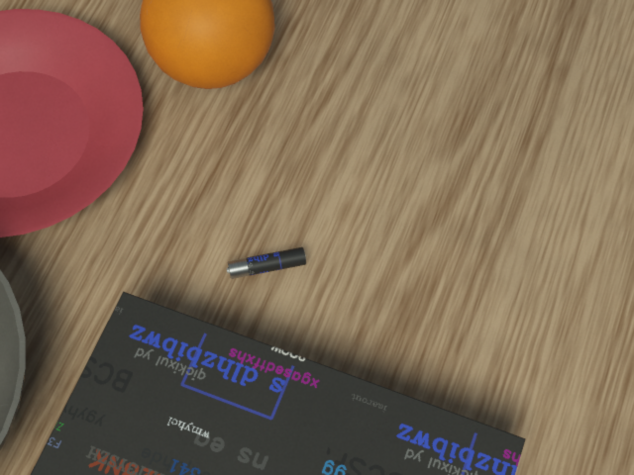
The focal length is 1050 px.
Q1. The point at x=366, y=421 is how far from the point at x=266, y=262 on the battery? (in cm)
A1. 12 cm

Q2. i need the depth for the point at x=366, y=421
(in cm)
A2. 51.7 cm

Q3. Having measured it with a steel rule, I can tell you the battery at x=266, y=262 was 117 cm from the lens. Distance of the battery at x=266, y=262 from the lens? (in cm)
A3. 117 cm

